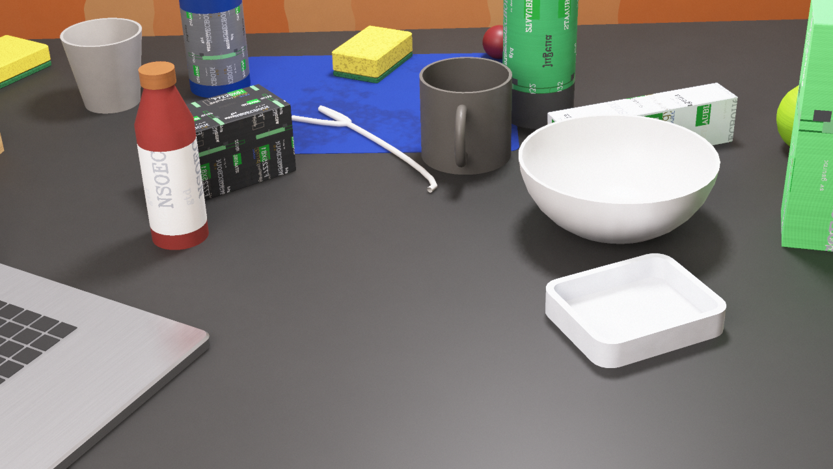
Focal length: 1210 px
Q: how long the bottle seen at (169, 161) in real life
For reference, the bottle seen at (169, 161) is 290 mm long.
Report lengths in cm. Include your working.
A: Actual size = 29.0 cm (from the question)
Answer: 29.0 cm
